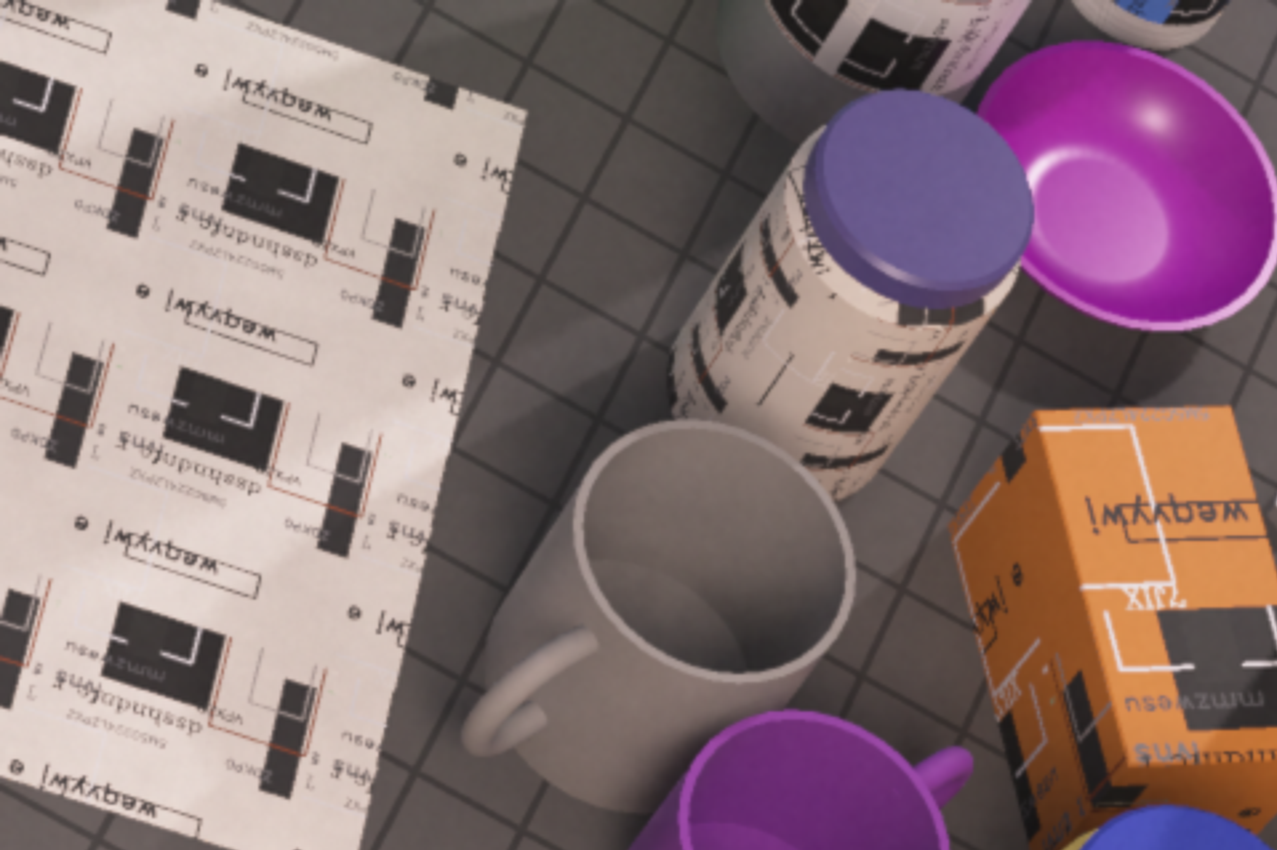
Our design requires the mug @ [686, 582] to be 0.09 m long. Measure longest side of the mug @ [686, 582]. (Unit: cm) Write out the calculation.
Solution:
Distance ≈ 187.4 cm
Edges: (561, 787), (780, 449)
Span in the image = √((780 - 561)² + (787 - 449)²) = 403 px
Focal length ≈ 6130 px
True span = distance · span in the image / focal length = 187.4 · 403 / 6130 = 12.3 cm
